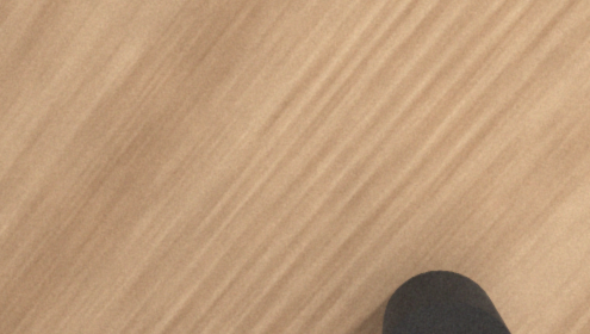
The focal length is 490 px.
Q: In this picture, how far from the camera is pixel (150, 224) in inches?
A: Estimated at 6 inches.
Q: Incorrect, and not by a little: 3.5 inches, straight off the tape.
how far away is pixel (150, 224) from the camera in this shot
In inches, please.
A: The depth is 3.5 inches.
